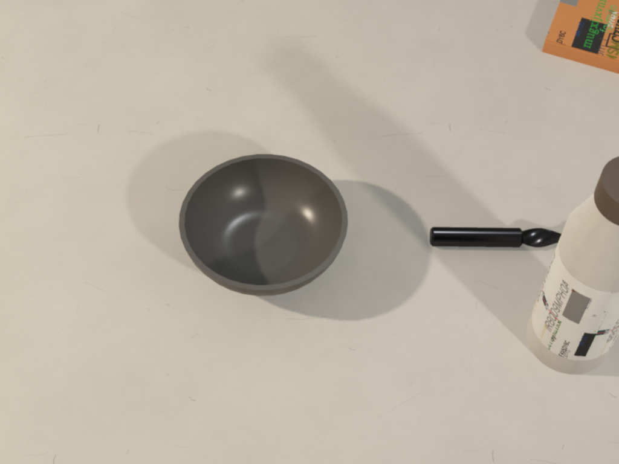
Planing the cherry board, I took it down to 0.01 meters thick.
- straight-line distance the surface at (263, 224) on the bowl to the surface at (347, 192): 0.055 meters
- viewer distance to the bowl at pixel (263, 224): 0.572 meters
